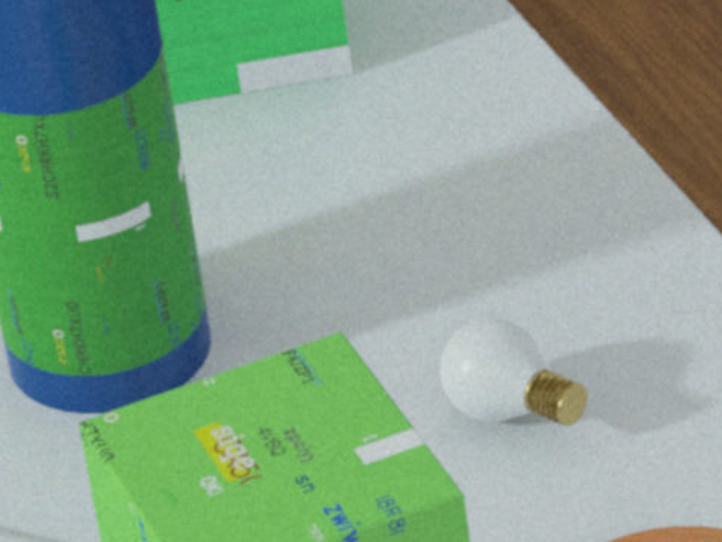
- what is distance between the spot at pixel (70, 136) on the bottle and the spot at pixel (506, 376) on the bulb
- The 3D distance between the spot at pixel (70, 136) on the bottle and the spot at pixel (506, 376) on the bulb comes to 0.149 m.
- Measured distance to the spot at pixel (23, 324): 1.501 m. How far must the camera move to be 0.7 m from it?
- That would be 0.801 m.
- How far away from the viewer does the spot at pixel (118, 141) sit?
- Measured from the camera, the spot at pixel (118, 141) is 1.458 m away.
